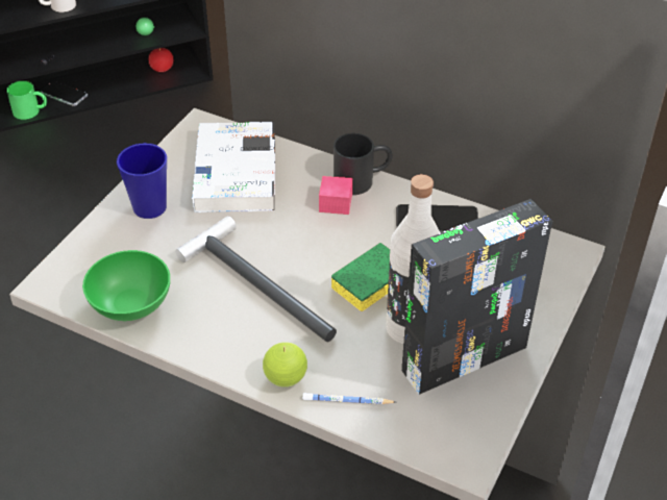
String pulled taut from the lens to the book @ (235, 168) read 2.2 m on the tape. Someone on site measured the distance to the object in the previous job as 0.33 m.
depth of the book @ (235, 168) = 2.2 m.
